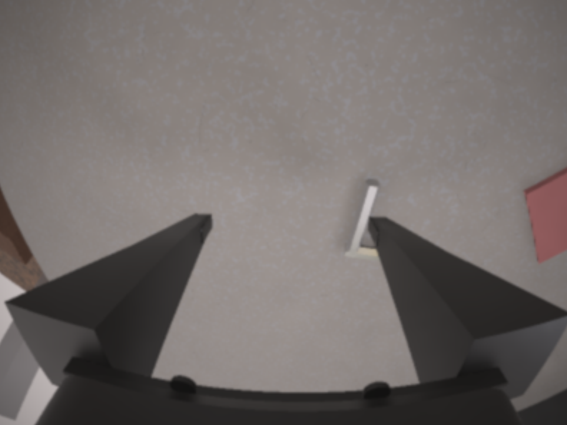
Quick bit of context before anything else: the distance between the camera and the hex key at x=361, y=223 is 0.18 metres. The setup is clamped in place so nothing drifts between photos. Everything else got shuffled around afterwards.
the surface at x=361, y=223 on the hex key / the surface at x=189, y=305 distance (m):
0.221
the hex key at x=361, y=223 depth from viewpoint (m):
0.18
